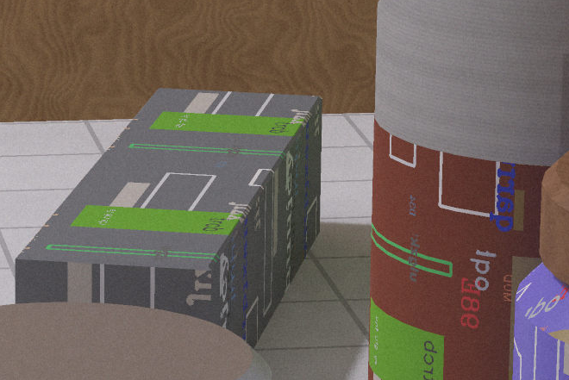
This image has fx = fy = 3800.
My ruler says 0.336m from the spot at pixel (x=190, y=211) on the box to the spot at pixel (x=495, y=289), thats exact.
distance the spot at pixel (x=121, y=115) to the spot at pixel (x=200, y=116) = 0.374m
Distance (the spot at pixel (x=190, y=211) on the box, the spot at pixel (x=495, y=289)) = 0.336m
